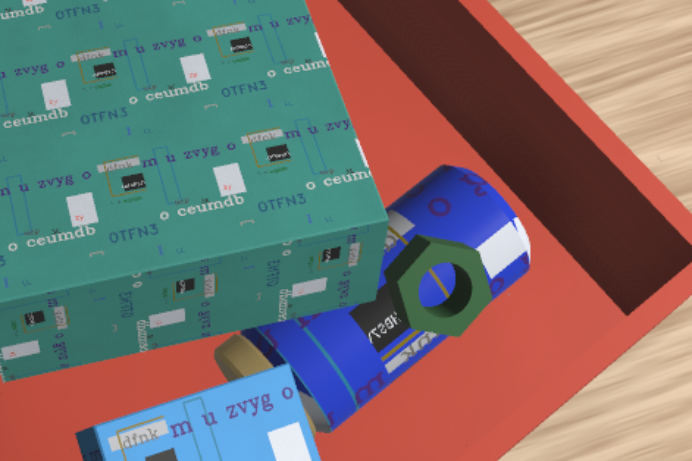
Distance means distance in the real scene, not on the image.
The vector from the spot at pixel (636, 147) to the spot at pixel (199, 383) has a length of 0.253 m.
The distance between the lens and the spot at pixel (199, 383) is 0.675 m.
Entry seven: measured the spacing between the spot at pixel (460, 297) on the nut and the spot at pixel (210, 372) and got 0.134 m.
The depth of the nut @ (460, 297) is 0.622 m.
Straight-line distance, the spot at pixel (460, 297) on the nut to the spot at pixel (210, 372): 0.134 m.
